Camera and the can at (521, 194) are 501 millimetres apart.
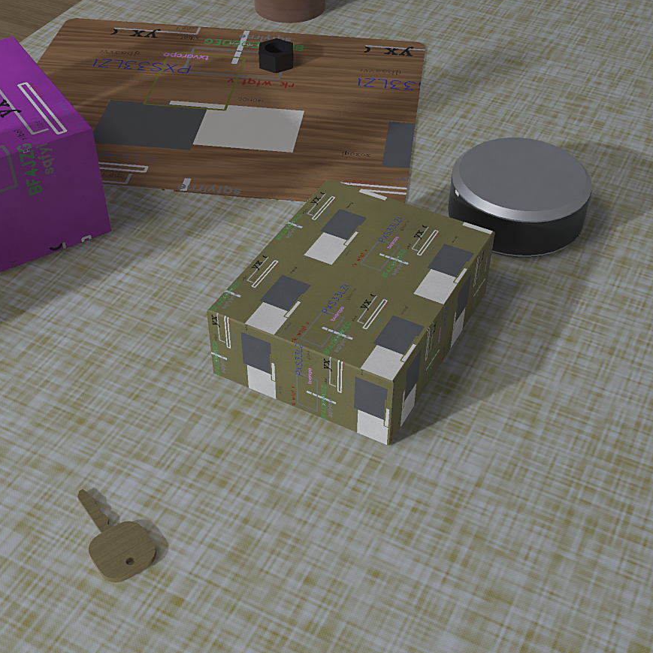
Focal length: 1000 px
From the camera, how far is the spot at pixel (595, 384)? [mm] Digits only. 448
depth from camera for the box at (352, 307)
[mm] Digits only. 426
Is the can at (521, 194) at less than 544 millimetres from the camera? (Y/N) Y
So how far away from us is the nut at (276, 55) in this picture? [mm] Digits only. 634
